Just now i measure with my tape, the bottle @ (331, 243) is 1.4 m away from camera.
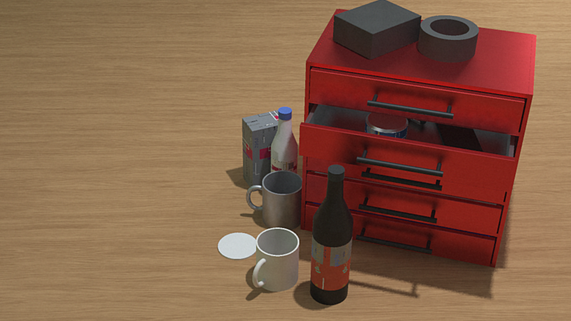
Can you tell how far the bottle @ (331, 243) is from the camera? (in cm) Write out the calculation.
Distance from the camera ≈ 140.0 cm (from the question)
So the depth is 140.0 cm.
